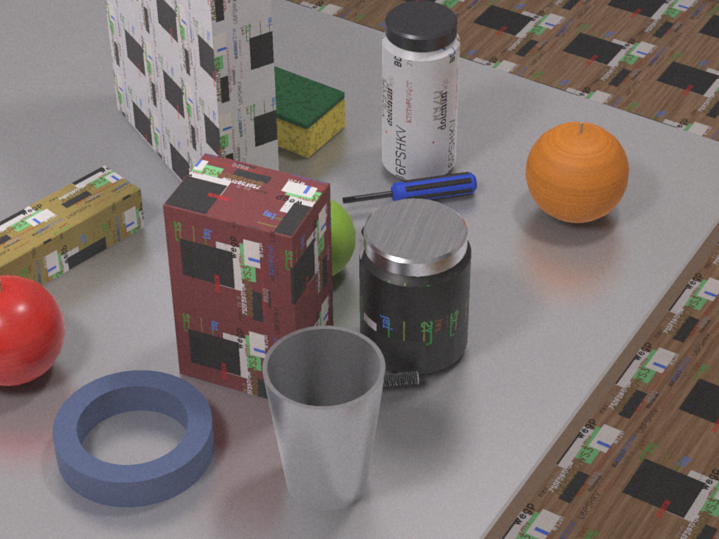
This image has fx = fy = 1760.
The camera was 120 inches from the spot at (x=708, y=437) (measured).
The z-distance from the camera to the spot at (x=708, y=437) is 120 inches.
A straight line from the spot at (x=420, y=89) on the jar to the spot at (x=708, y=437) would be 57 inches long.
